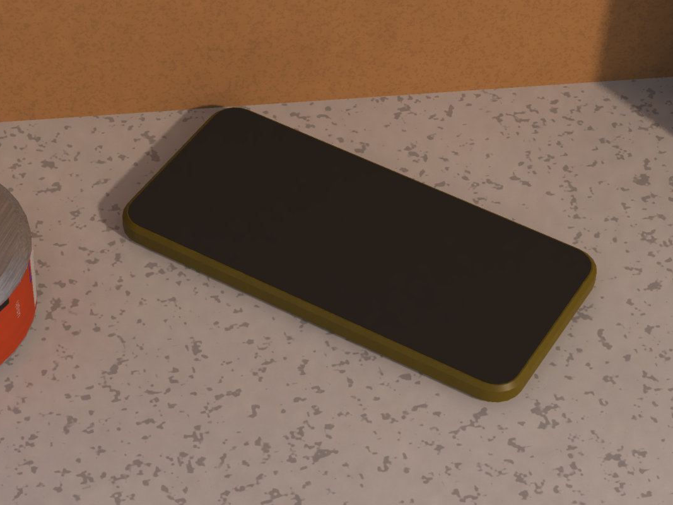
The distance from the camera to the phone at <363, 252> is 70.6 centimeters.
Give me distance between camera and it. 70.6 centimeters.
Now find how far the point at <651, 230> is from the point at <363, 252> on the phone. 10.4 centimeters.
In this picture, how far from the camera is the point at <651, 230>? 73 centimeters.
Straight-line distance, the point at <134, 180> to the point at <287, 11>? 8.1 centimeters.
